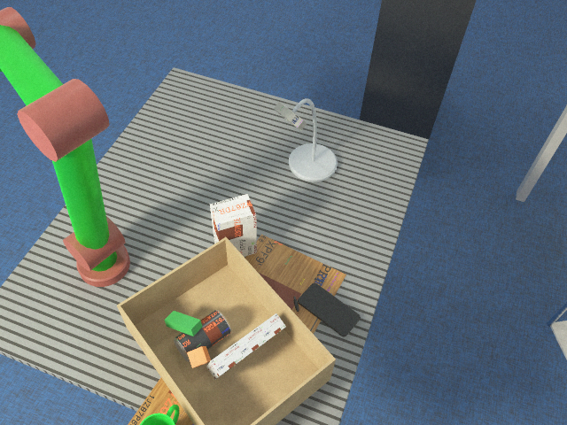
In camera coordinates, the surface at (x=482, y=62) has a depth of 130 inches.
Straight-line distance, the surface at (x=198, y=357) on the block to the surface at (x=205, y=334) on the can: 3.3 inches.
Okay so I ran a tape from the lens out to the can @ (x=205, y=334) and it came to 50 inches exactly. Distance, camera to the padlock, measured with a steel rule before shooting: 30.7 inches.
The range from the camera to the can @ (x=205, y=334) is 50 inches.
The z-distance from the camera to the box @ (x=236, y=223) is 52.8 inches.
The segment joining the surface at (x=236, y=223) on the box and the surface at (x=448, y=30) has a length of 50 inches.
